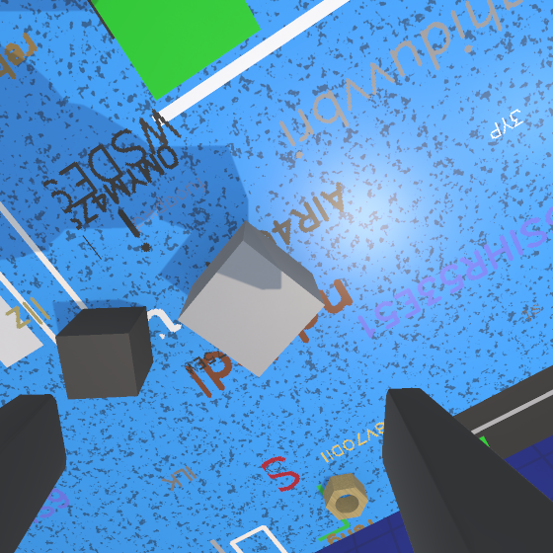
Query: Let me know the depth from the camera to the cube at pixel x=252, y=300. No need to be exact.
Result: 16 cm
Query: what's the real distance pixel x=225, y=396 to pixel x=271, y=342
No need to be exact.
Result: 6 cm
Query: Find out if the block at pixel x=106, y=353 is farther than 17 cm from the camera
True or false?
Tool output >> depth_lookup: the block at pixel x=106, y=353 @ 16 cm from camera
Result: False
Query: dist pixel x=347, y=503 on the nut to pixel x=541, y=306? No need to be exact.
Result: 13 cm
